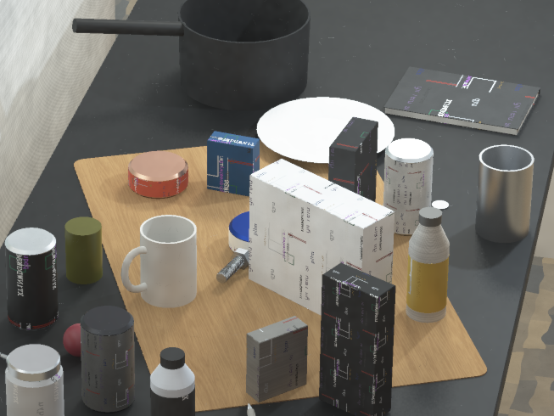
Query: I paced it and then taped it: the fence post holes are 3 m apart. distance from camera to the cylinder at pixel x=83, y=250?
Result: ~3.73 m.
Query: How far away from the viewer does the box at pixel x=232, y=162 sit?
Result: ~3.94 m.
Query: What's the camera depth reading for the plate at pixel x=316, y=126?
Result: ~4.14 m.
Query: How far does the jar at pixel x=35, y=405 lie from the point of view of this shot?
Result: ~3.34 m.
